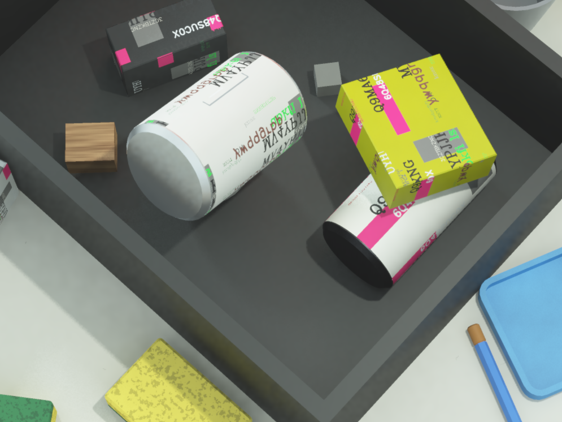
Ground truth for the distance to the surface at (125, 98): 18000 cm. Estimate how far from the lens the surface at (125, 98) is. That 18000 cm doesn't fit this picture. I'd estimate 129.5 cm.
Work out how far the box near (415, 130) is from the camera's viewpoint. approx. 117.6 cm
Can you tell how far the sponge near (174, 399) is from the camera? approx. 119.6 cm
